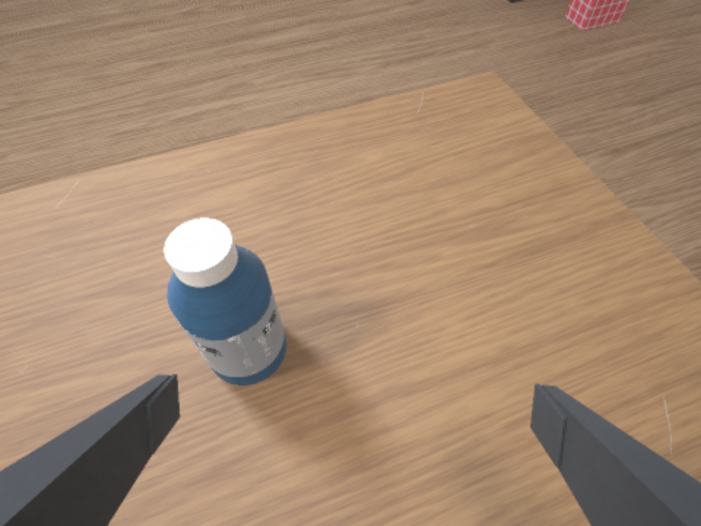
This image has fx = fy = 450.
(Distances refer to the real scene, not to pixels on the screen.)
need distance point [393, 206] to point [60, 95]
approximately 86.8 inches

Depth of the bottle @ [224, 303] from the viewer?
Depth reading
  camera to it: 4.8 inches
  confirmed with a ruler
4.8 inches

